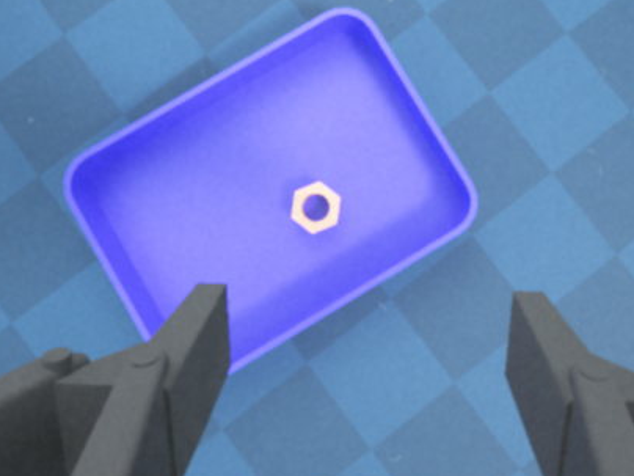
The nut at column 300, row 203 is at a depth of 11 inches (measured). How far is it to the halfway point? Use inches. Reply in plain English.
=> It works out to 5.5 inches.
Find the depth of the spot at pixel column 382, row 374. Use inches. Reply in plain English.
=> The depth is 11.6 inches.
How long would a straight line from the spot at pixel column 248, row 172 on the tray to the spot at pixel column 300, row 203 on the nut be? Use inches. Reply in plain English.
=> Straight line: 1.4 inches.
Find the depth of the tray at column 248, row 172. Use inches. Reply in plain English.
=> The camera is 11.5 inches from the tray at column 248, row 172.
